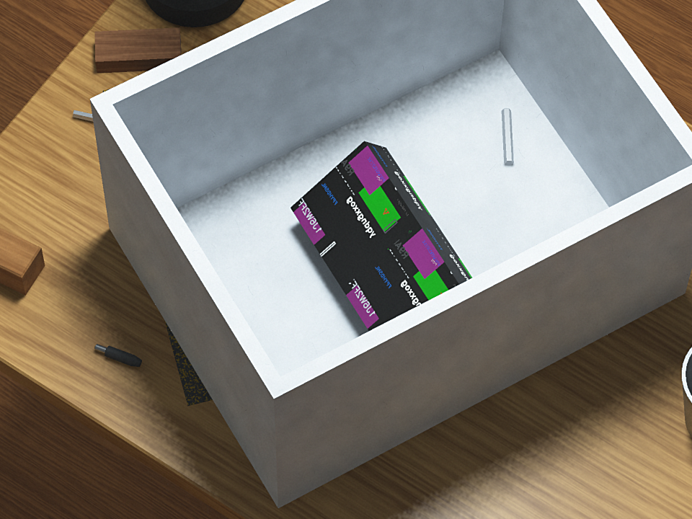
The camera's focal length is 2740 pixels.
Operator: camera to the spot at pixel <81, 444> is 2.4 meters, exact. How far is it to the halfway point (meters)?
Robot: Going by the figure you gave, it's 1.2 meters.
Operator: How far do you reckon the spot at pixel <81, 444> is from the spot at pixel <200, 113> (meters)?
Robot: I get 0.67 meters.
